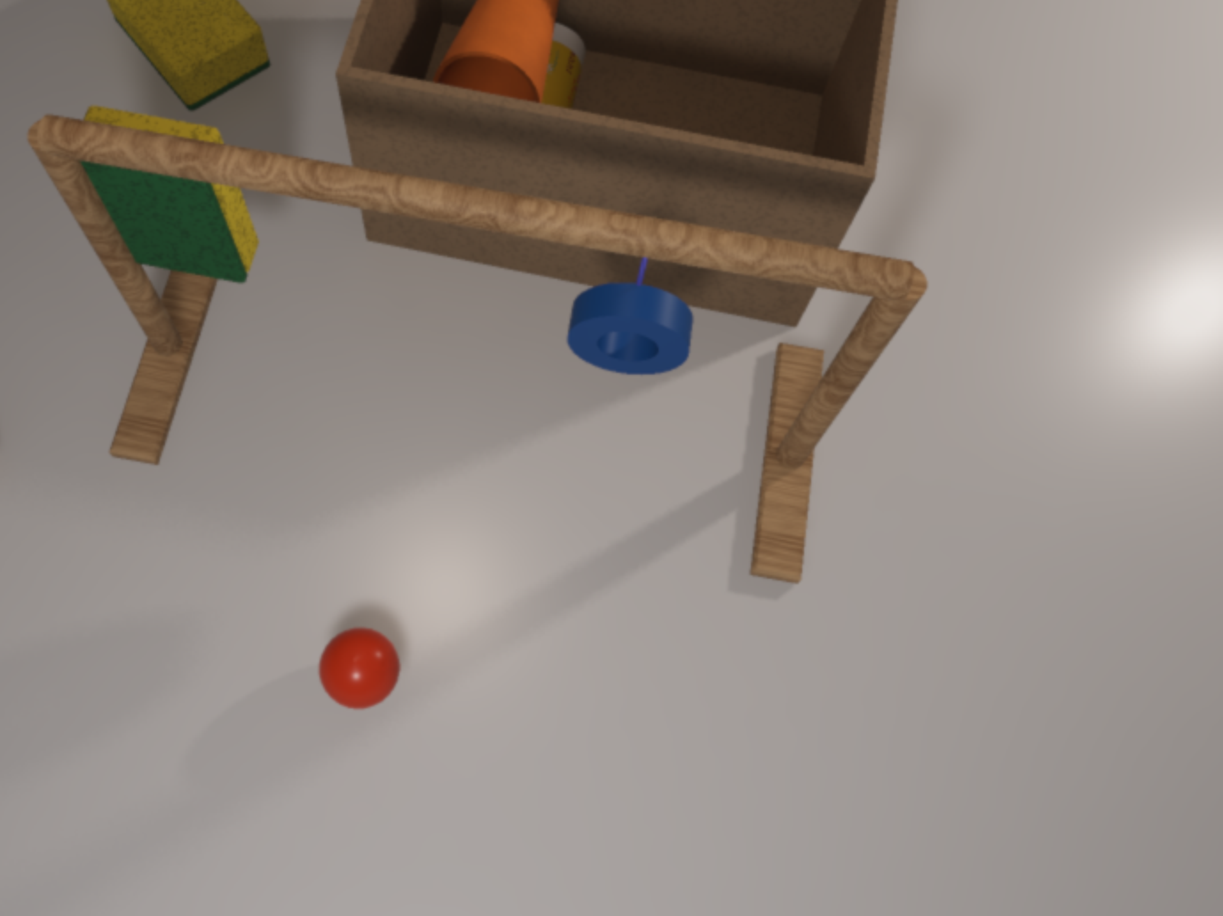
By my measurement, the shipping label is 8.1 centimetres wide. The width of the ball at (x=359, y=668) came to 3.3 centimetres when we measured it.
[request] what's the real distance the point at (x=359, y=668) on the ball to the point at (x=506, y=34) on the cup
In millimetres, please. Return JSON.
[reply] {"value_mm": 294}
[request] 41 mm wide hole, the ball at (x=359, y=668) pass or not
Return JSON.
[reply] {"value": true}
